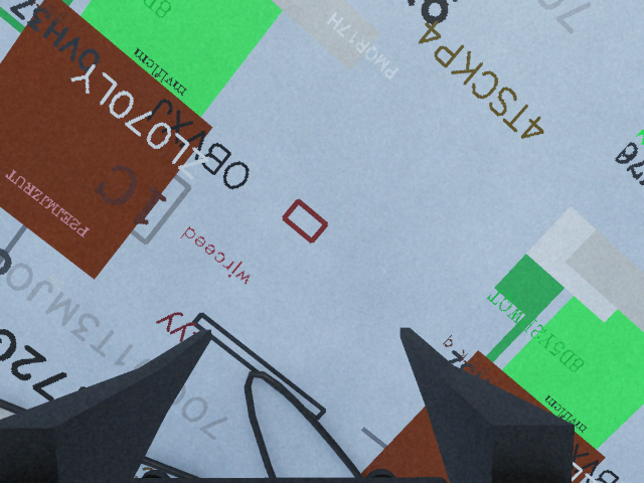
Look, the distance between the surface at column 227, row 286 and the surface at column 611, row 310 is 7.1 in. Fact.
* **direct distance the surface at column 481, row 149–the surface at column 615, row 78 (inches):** 2.5
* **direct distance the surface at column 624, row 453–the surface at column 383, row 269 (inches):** 6
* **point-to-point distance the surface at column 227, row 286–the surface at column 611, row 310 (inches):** 7.1
